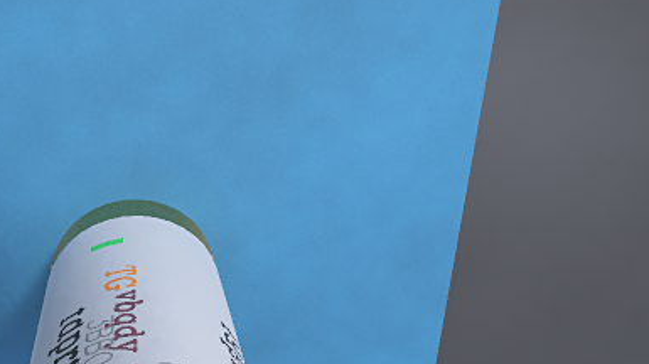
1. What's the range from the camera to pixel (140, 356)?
Roughly 5.2in.
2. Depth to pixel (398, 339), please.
Roughly 10.5in.
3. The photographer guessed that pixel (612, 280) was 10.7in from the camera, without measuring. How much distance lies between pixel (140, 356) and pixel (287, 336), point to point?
Roughly 4.9in.
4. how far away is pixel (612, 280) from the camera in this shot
Roughly 11.5in.
